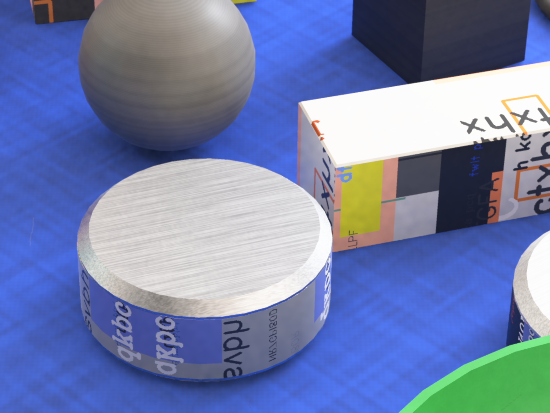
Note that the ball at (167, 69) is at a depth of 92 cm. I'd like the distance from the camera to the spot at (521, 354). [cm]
Depth: 73.4 cm.
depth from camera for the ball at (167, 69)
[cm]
The camera is 92 cm from the ball at (167, 69).
